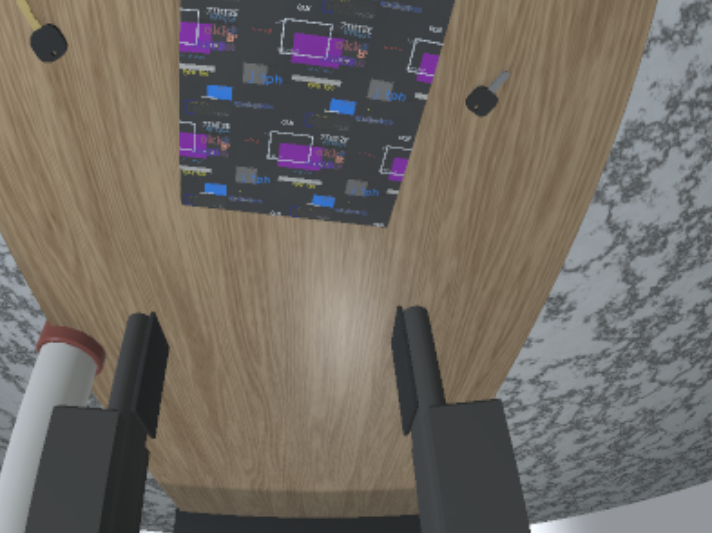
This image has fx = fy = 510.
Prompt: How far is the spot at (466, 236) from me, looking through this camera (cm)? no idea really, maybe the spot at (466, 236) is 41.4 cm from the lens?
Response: 45.9

